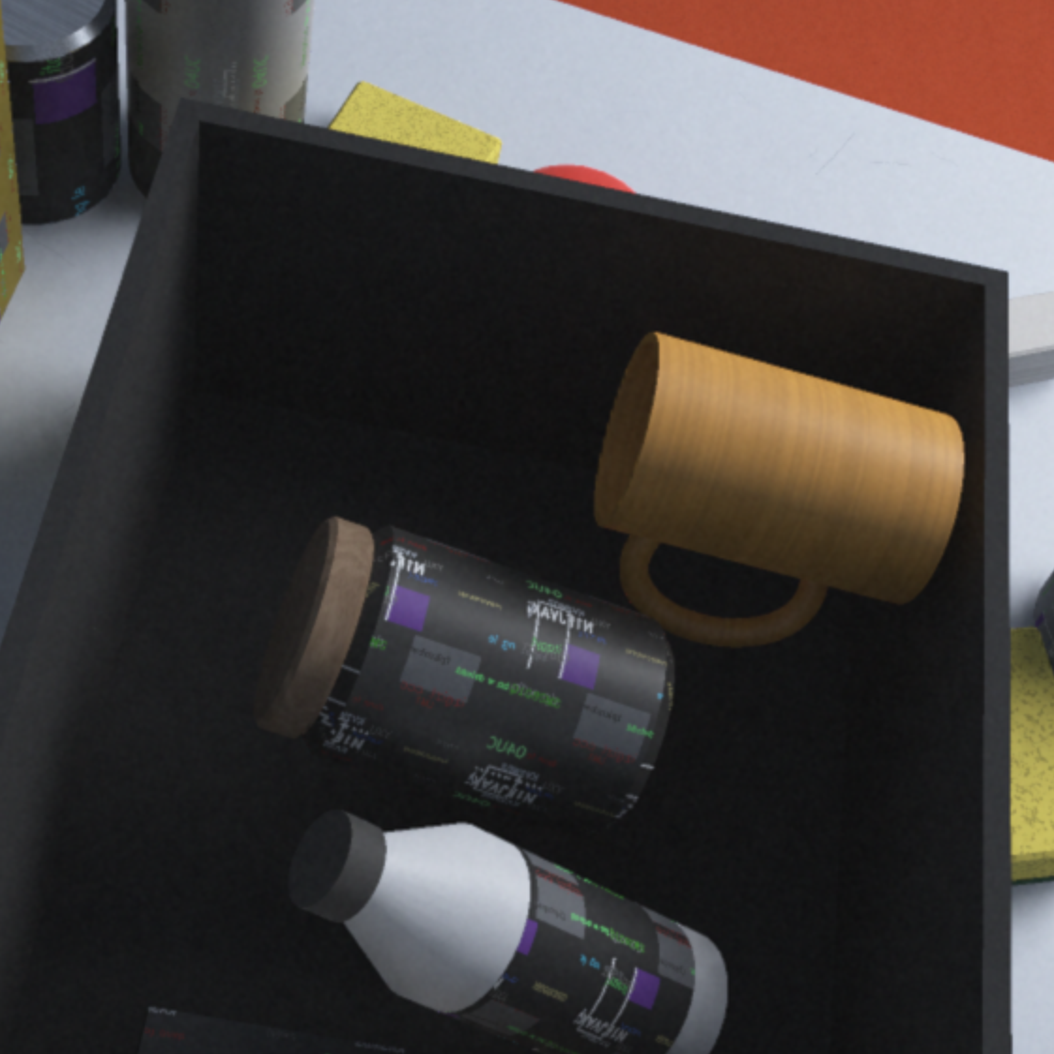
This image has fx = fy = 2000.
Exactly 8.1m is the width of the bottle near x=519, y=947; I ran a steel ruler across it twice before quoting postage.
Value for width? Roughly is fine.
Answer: About 0.05m, going by the photo. Is 8.1m a typo?
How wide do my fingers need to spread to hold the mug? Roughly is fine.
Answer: approx. 0.12m
